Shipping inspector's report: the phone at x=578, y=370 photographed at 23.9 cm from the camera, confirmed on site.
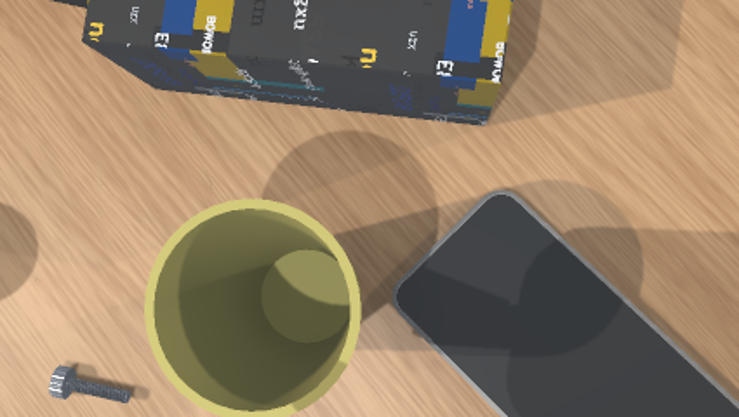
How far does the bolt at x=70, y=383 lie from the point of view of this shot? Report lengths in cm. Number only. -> 24.9
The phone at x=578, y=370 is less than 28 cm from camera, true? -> Yes
